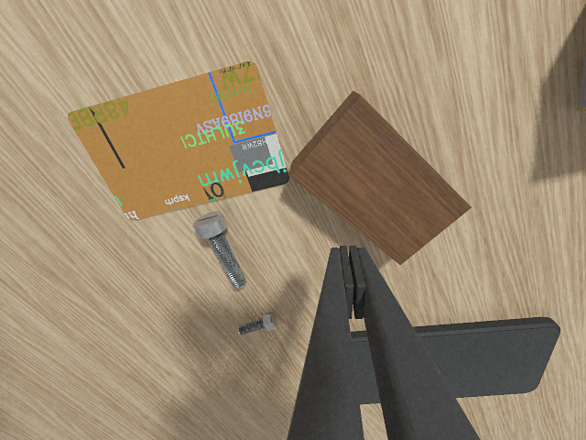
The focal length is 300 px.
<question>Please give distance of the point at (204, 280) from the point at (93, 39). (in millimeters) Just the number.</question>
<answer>121</answer>
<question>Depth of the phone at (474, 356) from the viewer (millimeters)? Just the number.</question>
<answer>186</answer>
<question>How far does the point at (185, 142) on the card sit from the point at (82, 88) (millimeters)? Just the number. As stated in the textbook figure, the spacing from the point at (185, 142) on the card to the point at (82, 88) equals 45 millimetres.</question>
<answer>45</answer>
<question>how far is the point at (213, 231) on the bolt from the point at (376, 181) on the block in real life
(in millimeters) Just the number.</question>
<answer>79</answer>
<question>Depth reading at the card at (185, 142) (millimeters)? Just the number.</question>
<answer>139</answer>
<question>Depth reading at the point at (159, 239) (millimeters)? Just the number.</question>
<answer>165</answer>
